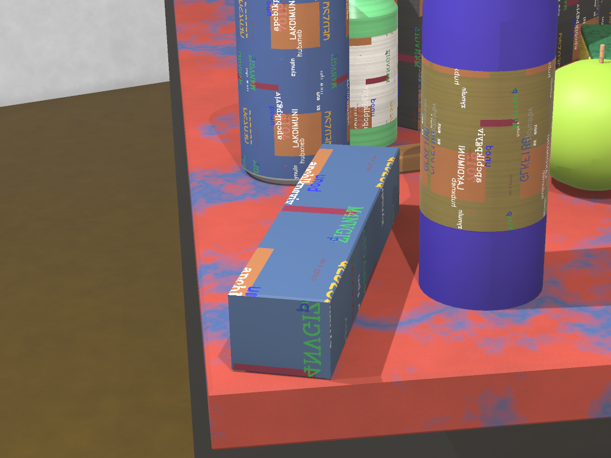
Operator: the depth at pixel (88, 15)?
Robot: 407.4 cm
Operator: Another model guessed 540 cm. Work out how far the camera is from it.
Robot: 407.4 cm
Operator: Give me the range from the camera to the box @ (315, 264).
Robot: 55.4 cm
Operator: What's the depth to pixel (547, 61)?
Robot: 55.6 cm
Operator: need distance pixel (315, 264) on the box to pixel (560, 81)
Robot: 22.5 cm
